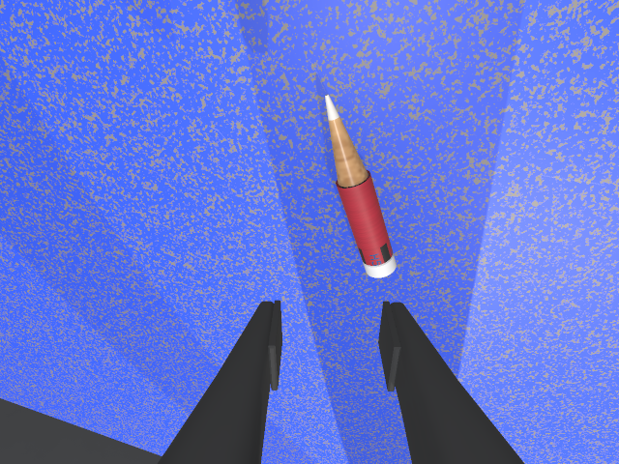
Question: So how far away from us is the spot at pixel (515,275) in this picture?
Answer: Roughly 198 mm.

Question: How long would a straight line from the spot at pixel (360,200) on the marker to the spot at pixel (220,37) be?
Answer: Estimated: 87 mm.

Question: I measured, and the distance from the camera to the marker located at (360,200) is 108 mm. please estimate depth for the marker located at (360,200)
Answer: It's 108 mm away.

